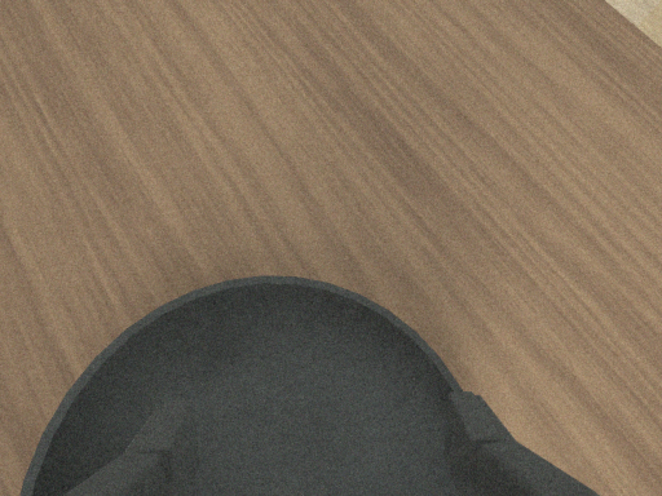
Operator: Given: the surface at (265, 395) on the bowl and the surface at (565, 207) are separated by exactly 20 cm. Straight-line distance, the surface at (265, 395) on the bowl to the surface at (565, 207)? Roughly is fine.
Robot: 20 cm
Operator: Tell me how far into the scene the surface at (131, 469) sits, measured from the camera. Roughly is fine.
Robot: 12 cm
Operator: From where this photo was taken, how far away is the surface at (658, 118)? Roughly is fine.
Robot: 31 cm
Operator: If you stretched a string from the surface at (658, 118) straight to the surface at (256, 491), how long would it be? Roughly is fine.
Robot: 34 cm
